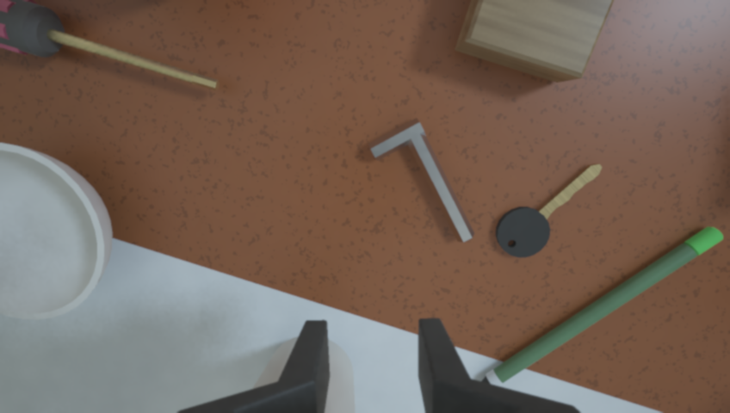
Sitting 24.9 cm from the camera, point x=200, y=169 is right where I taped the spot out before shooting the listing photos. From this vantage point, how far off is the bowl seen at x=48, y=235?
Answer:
About 25.8 cm
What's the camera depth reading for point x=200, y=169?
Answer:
24.9 cm
